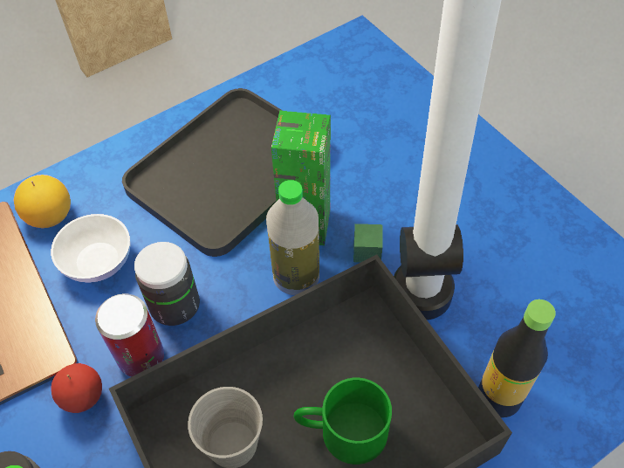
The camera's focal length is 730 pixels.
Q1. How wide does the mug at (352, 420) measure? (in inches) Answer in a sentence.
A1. The width of the mug at (352, 420) is 3.7 inches.

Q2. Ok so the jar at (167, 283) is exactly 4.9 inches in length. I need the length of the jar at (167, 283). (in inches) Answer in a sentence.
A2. The longest visible dimension of the jar at (167, 283) is 4.9 inches.

